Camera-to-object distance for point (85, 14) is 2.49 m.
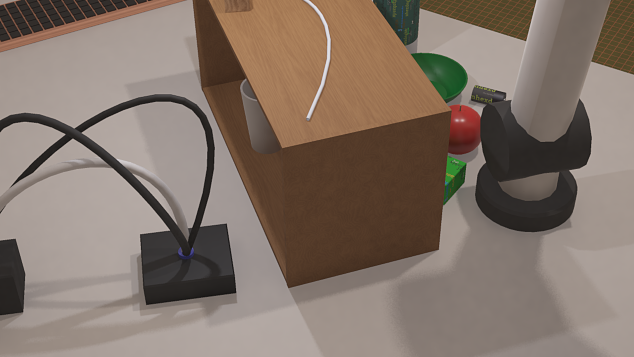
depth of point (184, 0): 2.57 m
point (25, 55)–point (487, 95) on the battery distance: 1.05 m
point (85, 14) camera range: 2.49 m
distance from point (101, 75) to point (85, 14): 0.23 m
